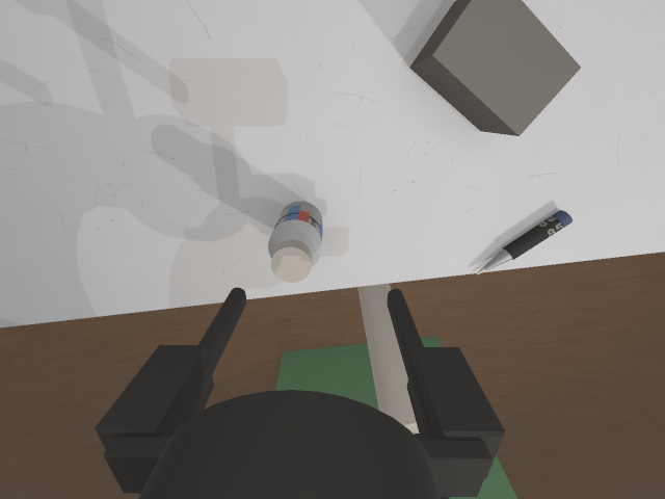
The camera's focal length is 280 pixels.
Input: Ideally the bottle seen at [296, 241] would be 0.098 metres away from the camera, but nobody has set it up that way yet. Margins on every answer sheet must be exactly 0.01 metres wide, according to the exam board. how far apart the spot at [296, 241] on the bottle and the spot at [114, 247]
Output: Approx. 0.222 metres
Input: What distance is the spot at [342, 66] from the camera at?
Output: Approx. 0.232 metres
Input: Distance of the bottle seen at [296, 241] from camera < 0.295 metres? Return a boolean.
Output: True
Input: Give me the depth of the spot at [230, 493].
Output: Approx. 0.05 metres
